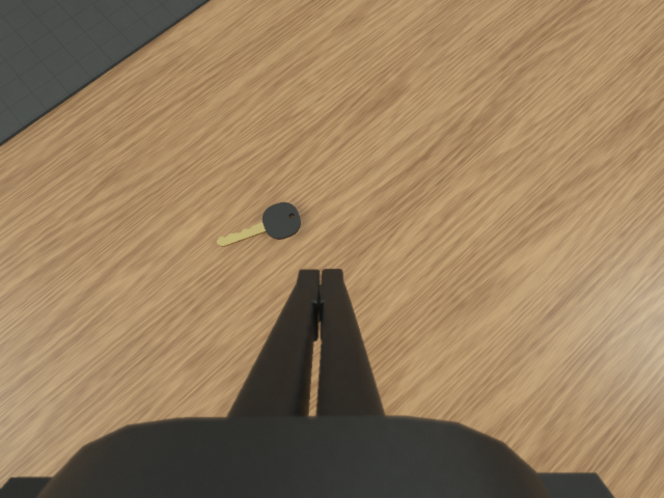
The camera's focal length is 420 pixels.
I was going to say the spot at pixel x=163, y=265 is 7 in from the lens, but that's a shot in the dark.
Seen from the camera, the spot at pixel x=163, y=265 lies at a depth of 11 in.
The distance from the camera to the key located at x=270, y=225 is 11.1 in.
